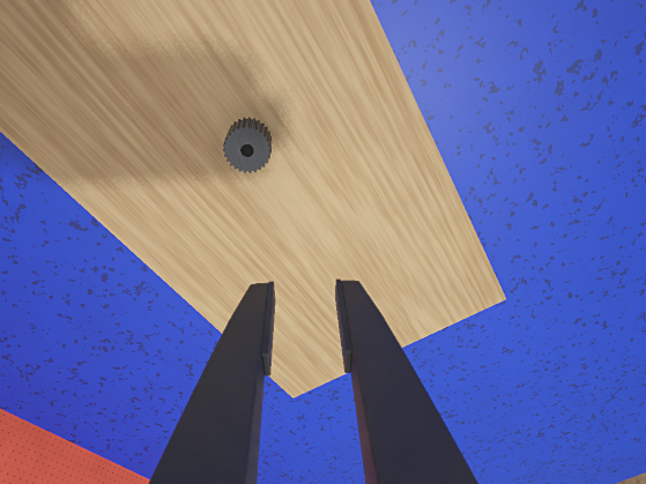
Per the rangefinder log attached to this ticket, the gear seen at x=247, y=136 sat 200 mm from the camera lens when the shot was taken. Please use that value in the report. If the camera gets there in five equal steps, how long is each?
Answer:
40 mm
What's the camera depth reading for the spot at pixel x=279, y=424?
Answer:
374 mm
